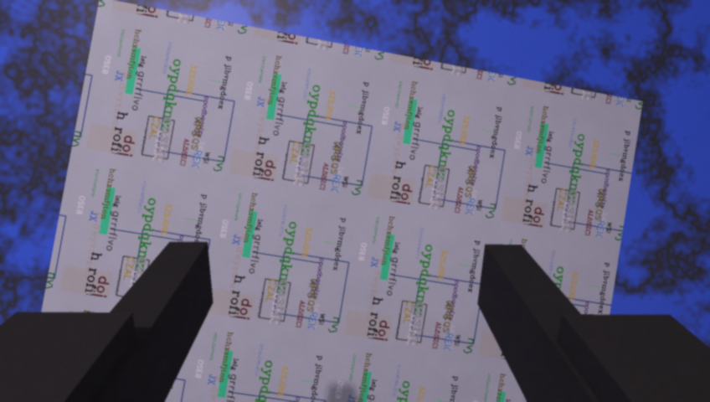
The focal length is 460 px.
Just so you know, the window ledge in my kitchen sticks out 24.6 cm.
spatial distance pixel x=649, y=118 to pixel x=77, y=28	31.1 cm.
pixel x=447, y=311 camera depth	24.9 cm.
